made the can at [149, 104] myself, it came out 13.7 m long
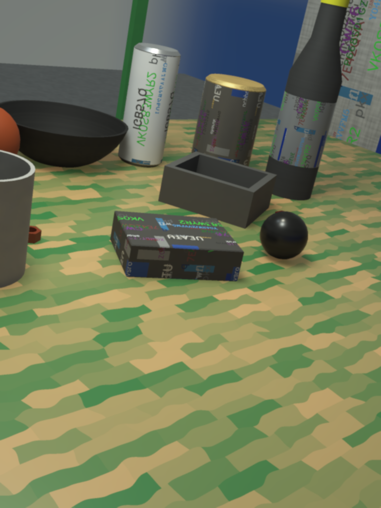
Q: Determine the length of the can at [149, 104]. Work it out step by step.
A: 13.7 m can't be right, so I'll go by the picture.
Distance from the camera ≈ 76.0 cm
Endpoints: (138, 166), (158, 45)
Apparent size = √((158 - 138)² + (166 - 45)²) = 123 px
Focal length ≈ 670 px
True size = distance from the camera × apparent size / focal length = 76.0 × 123 / 670 = 14.0 cm
